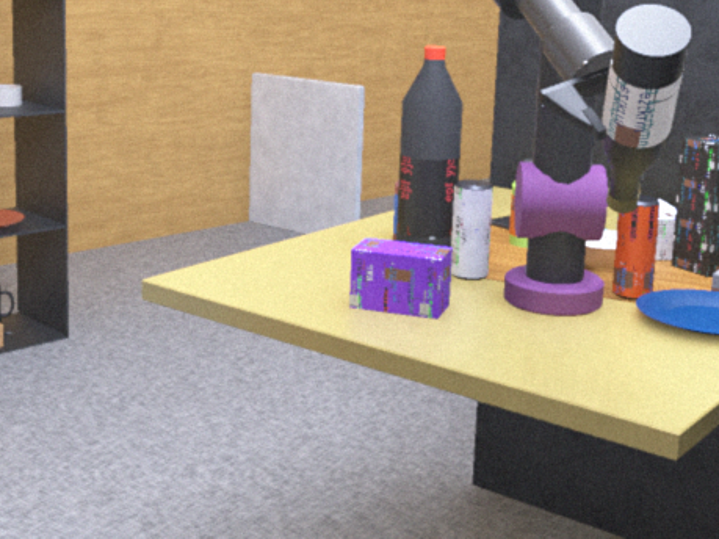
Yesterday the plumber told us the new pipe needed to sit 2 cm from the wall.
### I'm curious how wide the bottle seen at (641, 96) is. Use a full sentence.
The bottle seen at (641, 96) measures 5.6 cm across.

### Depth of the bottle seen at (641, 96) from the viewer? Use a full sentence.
The z-distance from the camera to the bottle seen at (641, 96) is 99.3 cm.

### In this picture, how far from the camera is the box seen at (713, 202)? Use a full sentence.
Along the camera's viewing axis, the box seen at (713, 202) is 167.7 cm out.

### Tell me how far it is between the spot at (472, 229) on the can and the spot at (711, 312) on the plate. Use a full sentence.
Between the spot at (472, 229) on the can and the spot at (711, 312) on the plate, the distance is 33 cm.

